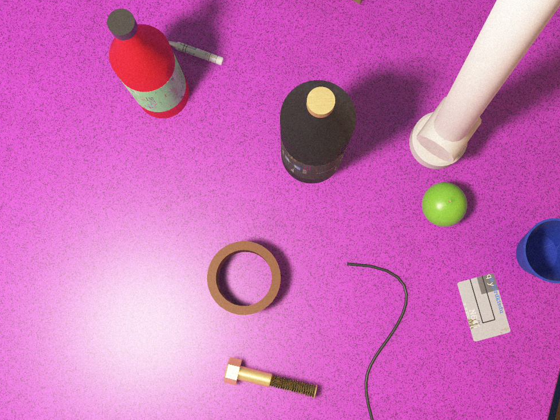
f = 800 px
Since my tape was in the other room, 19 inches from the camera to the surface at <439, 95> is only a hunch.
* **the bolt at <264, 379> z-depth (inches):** 43.2
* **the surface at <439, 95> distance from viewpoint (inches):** 45.8
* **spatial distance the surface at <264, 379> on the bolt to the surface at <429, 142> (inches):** 15.3
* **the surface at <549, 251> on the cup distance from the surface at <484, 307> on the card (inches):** 4.8
